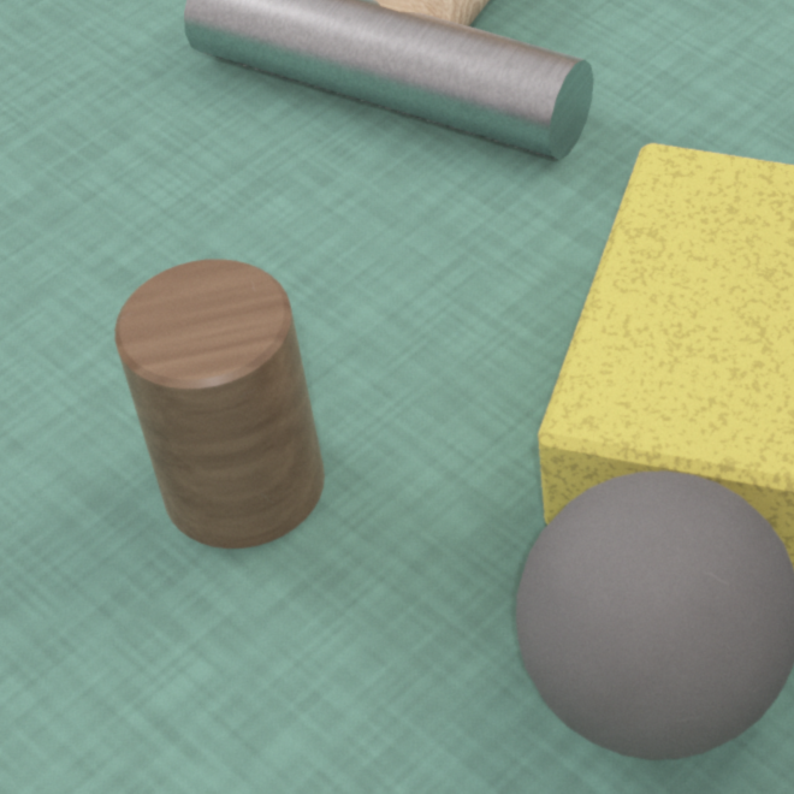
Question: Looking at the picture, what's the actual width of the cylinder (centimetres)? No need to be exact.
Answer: about 4 cm

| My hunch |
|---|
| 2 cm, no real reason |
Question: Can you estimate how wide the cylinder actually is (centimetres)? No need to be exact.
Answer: about 4 cm

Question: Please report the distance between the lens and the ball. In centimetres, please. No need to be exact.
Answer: about 38 cm

